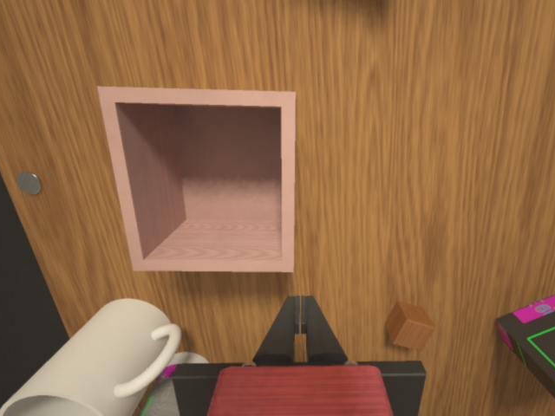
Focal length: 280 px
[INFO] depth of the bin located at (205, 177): 25 cm
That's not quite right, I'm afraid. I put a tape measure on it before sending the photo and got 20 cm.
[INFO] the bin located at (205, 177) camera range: 20 cm
